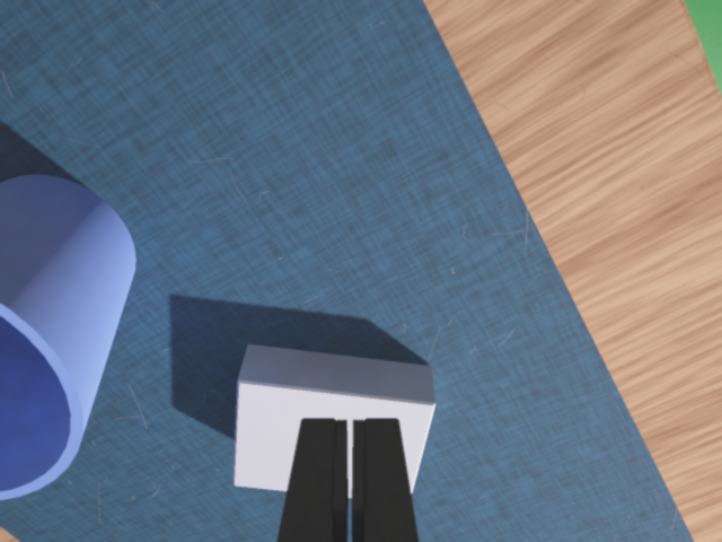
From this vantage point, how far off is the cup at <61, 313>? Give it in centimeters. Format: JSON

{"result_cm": 15.3}

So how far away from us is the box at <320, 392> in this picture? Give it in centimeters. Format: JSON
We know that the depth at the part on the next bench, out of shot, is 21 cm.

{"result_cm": 21.9}

